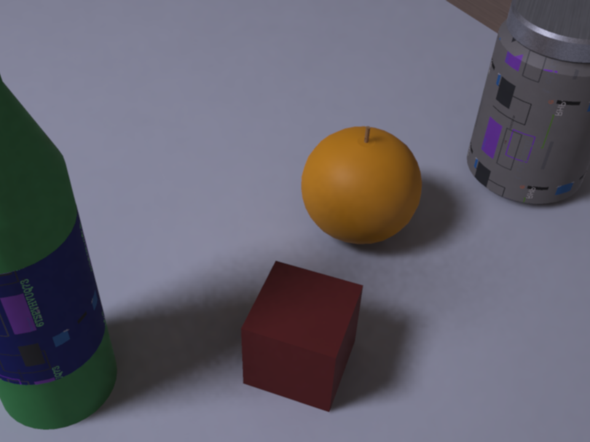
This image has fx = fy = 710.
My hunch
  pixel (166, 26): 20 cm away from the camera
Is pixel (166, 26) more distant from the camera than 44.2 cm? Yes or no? yes
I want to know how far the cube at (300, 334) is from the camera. about 33.5 cm
